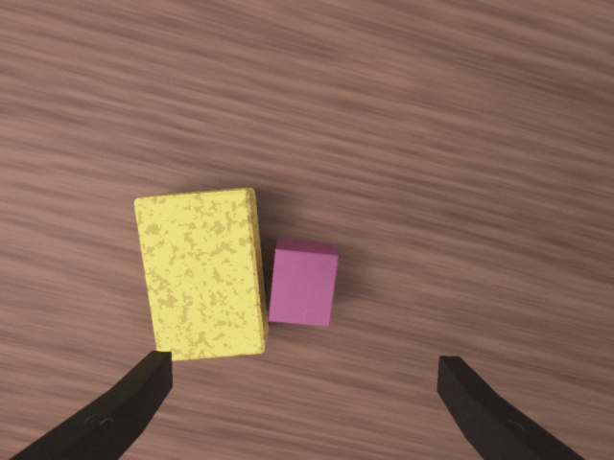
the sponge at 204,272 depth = 210 millimetres
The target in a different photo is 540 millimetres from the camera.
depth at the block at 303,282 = 215 millimetres
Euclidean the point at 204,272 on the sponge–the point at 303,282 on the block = 58 millimetres
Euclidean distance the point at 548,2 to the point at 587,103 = 69 millimetres
